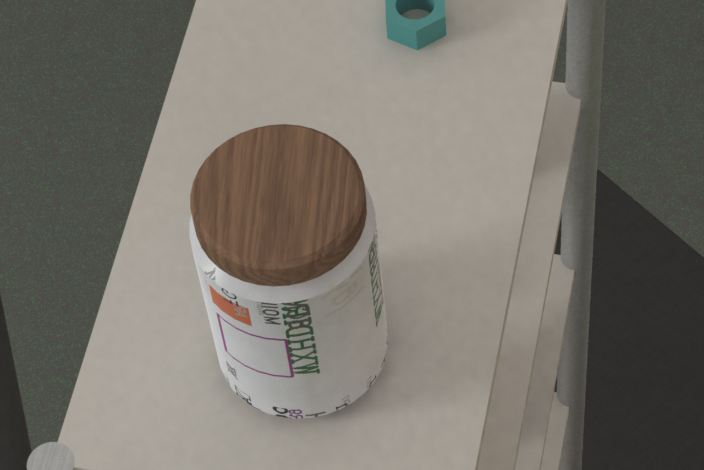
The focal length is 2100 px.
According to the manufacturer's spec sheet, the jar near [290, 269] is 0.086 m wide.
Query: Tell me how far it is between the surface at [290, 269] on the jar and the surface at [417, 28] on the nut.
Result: 0.274 m.
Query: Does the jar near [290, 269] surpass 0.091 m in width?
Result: No.
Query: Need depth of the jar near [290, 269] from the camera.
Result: 0.959 m.
